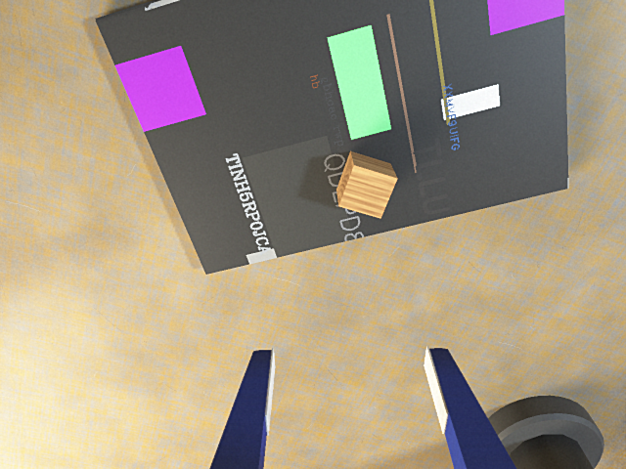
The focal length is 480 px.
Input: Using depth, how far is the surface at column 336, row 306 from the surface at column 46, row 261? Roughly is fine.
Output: 7 inches
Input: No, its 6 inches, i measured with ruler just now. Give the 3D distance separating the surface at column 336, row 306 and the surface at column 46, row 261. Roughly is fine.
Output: 6 inches
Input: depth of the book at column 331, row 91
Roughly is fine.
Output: 8 inches
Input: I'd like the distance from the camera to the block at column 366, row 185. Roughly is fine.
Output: 8 inches
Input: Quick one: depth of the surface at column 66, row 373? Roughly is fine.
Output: 11 inches
